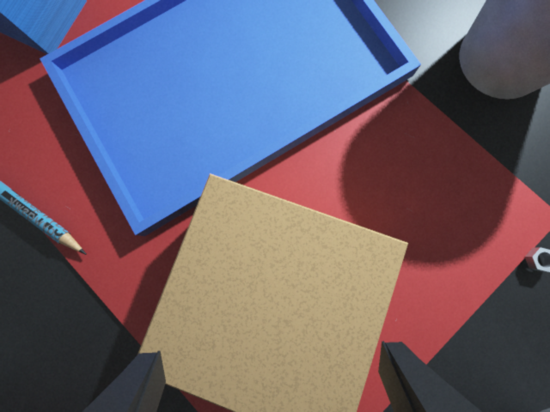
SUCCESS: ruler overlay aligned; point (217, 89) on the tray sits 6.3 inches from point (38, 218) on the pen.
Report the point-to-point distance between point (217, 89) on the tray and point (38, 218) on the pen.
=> Based on your figure, 6.3 inches.
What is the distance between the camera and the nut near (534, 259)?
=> The depth is 9.1 inches.
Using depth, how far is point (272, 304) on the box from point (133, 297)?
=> Straight line: 4.5 inches.
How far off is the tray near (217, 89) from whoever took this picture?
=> 10.3 inches.
